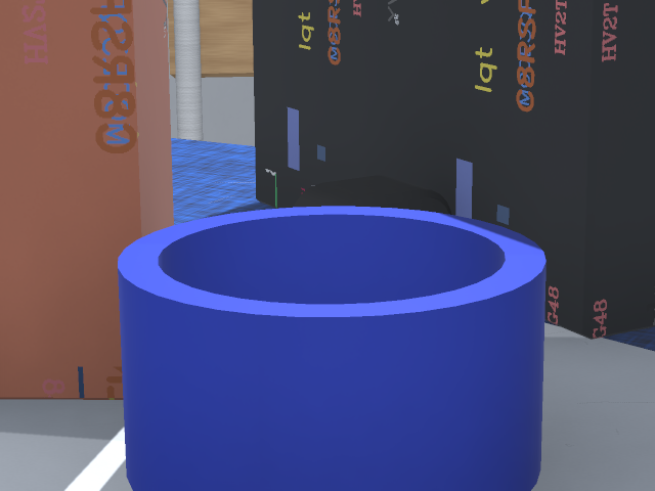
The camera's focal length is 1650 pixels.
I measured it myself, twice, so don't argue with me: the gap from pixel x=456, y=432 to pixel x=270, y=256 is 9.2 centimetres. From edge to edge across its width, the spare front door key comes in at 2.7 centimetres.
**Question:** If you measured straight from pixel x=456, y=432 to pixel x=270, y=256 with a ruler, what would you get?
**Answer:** 9.2 centimetres

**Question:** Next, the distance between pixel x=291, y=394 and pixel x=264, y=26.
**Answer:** 32.2 centimetres

